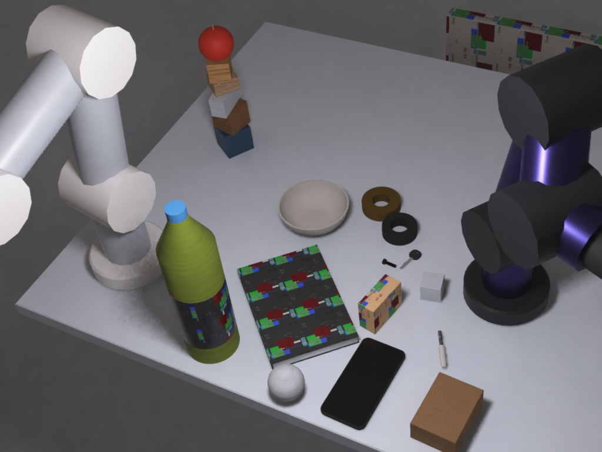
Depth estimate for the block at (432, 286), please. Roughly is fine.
around 1.5 m
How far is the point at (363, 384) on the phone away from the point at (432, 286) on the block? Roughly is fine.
around 0.2 m
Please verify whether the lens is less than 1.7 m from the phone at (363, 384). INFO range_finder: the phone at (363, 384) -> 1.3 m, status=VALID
yes
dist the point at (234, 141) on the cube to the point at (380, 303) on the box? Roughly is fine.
around 0.5 m
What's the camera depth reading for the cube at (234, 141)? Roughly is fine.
around 1.7 m
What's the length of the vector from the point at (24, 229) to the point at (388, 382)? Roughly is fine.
around 1.8 m
